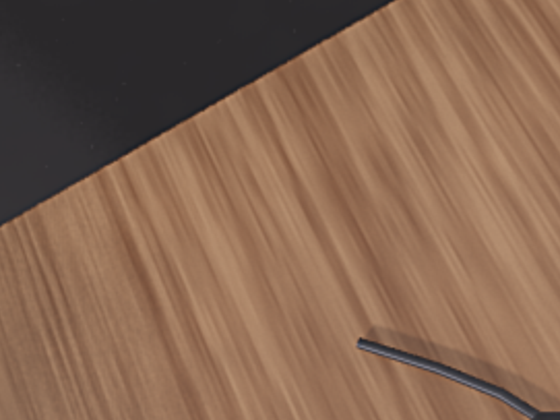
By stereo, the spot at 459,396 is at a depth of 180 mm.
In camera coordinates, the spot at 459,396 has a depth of 180 mm.
